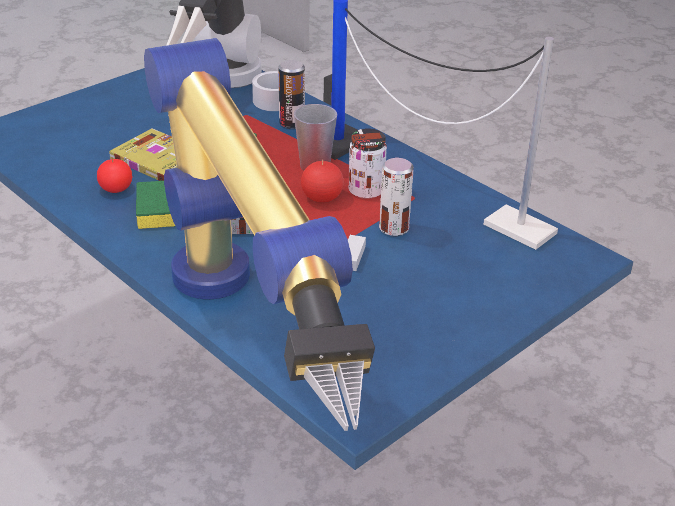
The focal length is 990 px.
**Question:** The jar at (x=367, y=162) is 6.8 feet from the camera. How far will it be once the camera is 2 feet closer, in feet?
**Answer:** 4.8 feet

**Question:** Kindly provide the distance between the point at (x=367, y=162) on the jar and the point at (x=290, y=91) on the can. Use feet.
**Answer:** Around 1.2 feet

